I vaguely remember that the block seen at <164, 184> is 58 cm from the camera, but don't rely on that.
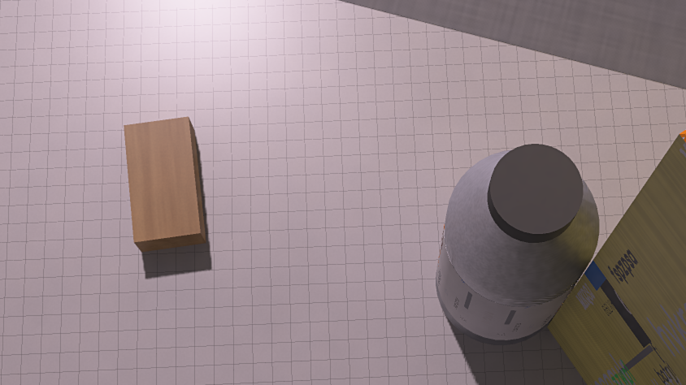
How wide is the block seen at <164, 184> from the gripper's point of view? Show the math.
Distance ≈ 58.1 cm
Edge pixels: (129, 187), (199, 180)
Apparent span = sqrt((199 - 129)^2 + (187 - 180)^2) = 70 px
Focal length ≈ 1370 px
Real span = distance * apparent span / focal length = 58.1 * 70 / 1370 = 3.0 cm
